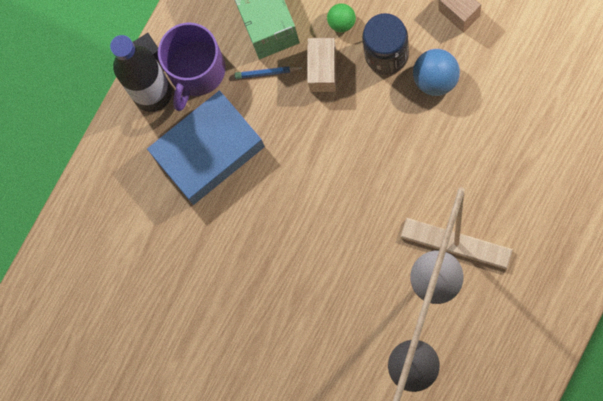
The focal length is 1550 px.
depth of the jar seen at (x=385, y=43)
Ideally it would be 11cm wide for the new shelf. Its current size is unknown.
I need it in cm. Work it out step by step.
Actual size ≈ 6.5 cm
Edges: (362, 43), (408, 43)
Size in pixels = 408 - 362 = 46 px
Depth = focal length * actual size / size in pixels = 1550 * 6.5 / 46 = 219.0 cm
